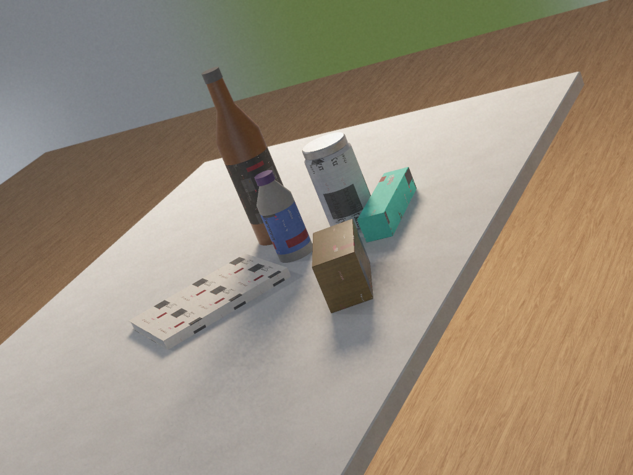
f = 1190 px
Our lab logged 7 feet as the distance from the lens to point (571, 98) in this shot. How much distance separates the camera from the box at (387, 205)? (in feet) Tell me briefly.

The box at (387, 205) sits 5.9 feet from the camera.

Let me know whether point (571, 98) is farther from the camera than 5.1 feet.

Yes

